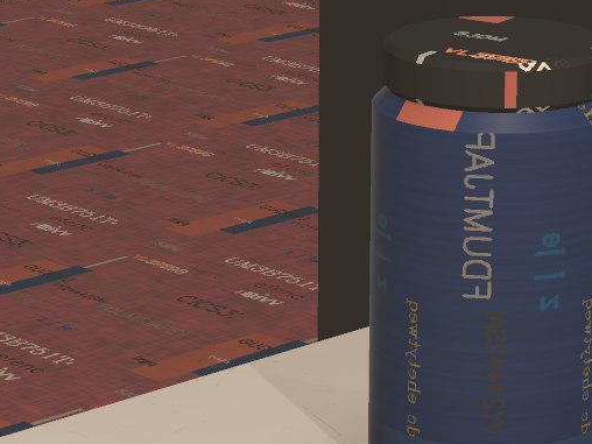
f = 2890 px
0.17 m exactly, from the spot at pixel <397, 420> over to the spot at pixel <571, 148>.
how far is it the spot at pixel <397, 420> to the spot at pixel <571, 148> According to the information above, 0.17 m.
